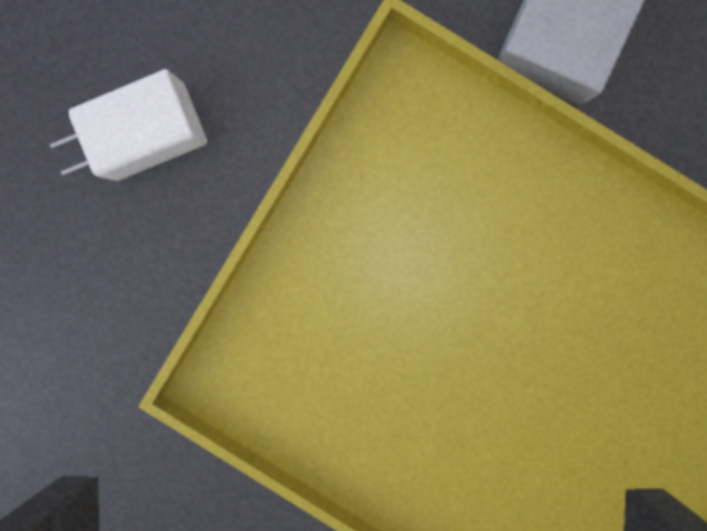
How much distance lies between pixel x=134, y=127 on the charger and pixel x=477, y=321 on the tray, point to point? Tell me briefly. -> It comes to 0.172m.
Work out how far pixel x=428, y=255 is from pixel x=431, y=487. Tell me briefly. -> approx 0.108m
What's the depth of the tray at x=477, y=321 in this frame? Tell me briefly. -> Close to 0.241m.
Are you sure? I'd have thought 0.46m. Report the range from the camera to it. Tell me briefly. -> The tray at x=477, y=321 sits about 0.241m away.
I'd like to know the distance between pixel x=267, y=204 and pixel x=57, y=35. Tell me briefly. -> Approximately 0.129m.
